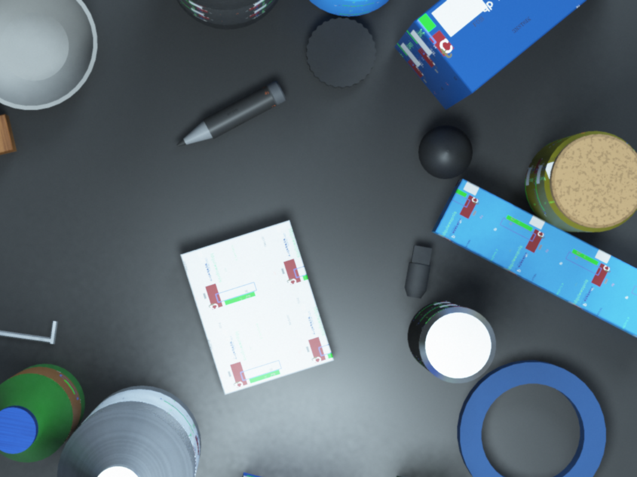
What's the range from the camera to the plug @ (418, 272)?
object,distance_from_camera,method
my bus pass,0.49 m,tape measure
1.74 m
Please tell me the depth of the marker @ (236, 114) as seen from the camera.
1.73 m
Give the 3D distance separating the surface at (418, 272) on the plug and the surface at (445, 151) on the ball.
0.09 m
